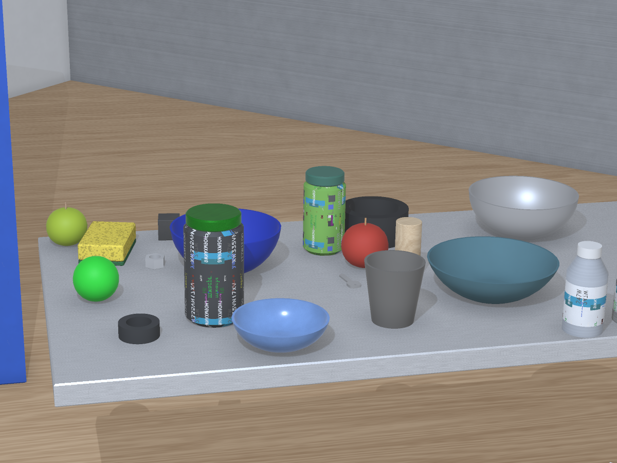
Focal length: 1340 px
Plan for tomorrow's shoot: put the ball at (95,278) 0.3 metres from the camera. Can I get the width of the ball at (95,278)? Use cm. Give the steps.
Depth ~ 175.7 cm
Edges: (79, 294), (112, 262)
Size in the image = sqrt((112 - 79)**2 + (294 - 262)**2) = 46 px
Actual size = depth * size in the image / focal length = 175.7 * 46 / 1340 = 6.0 cm
